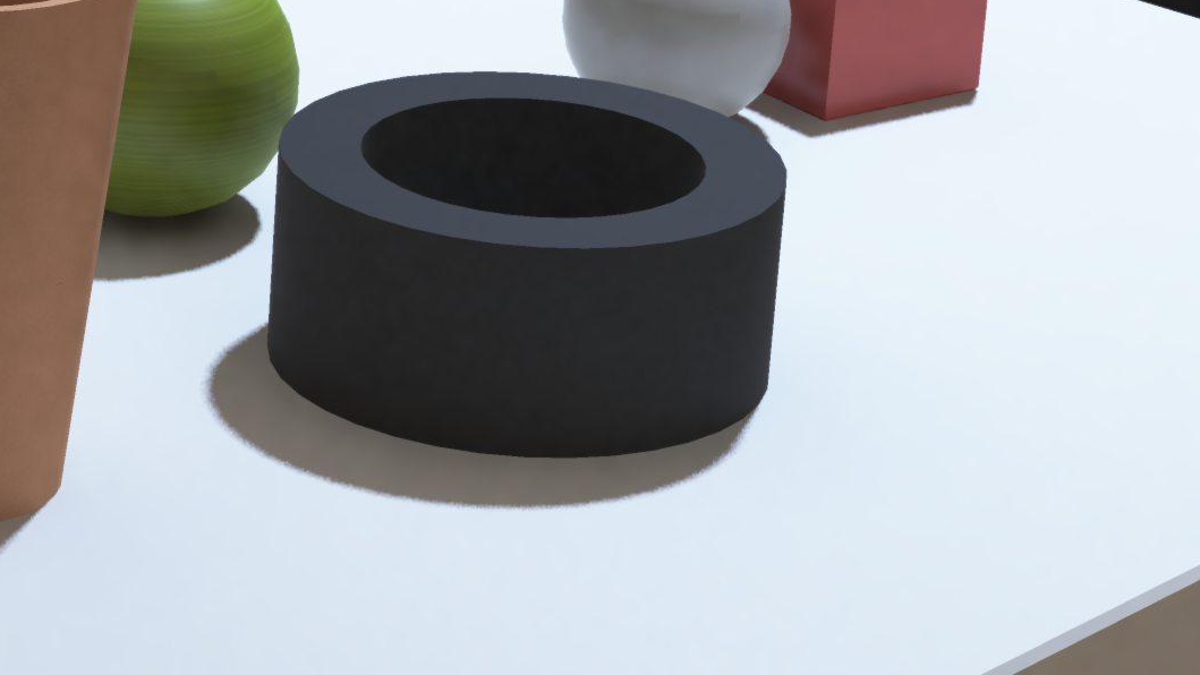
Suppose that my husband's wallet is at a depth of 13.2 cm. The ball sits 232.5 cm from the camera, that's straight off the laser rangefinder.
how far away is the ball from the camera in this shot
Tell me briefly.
The ball sits 232.5 cm from the camera.
